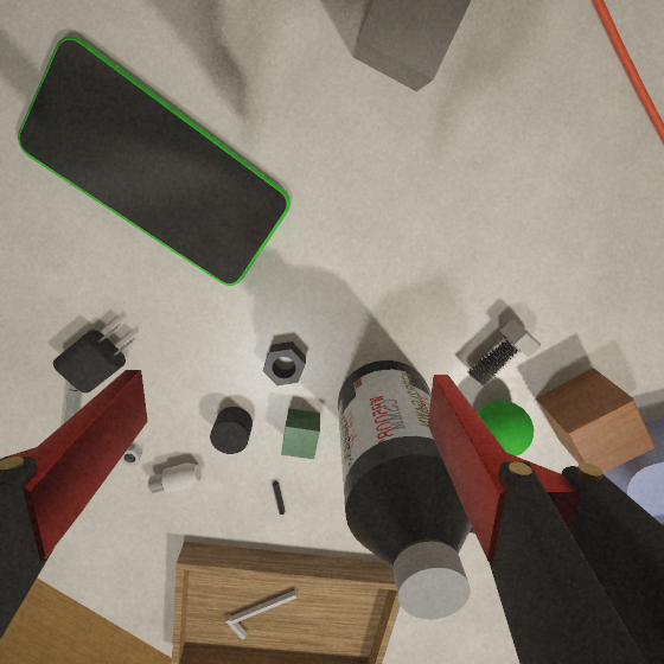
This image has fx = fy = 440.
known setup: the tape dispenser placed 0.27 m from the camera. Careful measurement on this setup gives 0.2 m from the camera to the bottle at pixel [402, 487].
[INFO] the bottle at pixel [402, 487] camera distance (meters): 0.2
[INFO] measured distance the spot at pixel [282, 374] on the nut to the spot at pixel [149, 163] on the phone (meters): 0.15
